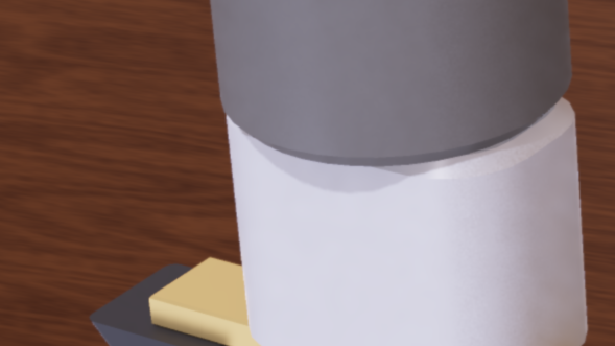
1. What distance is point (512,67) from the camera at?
52.2 centimeters
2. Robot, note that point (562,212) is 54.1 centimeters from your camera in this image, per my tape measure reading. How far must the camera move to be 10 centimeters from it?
44.1 centimeters
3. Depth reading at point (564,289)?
54.6 centimeters
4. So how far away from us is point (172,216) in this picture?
327.9 centimeters
